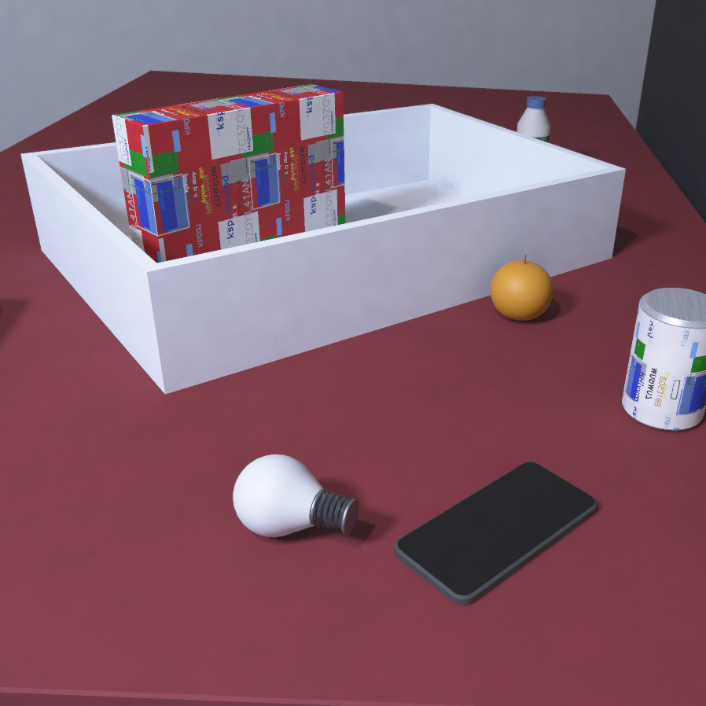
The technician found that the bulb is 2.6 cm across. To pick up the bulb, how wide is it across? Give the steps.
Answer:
True size = 2.6 cm (given)
So the width is 2.6 cm.
